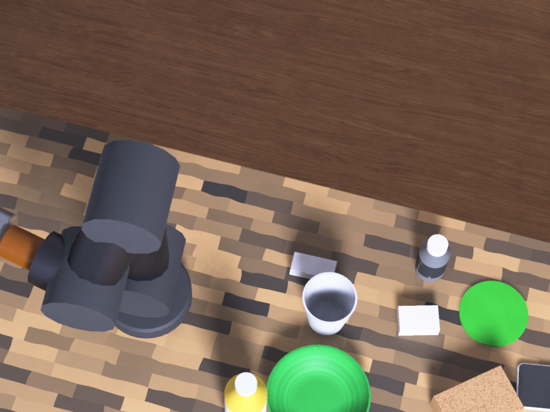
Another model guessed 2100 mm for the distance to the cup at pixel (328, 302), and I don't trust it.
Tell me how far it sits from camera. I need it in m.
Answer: 2.07 meters
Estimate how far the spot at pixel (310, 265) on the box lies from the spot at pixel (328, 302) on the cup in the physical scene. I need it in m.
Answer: 0.06 meters
